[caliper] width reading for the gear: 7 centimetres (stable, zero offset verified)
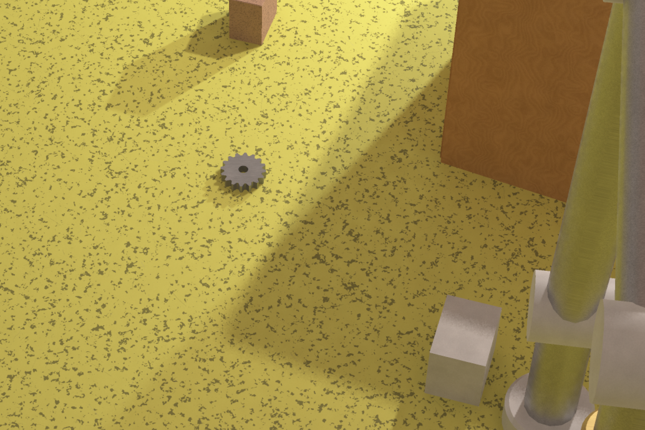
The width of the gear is 7 centimetres.
